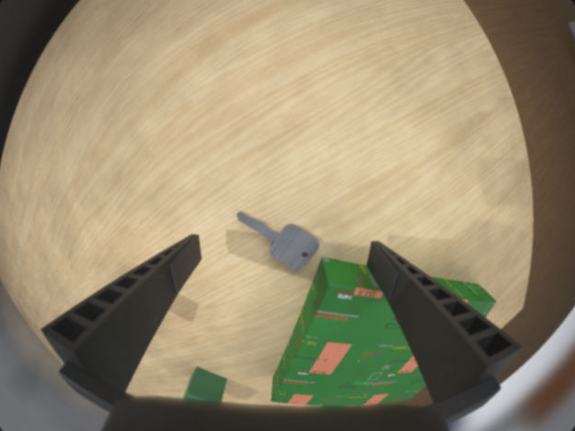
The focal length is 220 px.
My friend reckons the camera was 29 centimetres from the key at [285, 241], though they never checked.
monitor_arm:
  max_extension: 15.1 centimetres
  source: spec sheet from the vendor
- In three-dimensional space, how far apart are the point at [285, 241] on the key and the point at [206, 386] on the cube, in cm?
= 19
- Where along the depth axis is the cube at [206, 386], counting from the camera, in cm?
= 17.6
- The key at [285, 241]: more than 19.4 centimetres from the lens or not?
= no
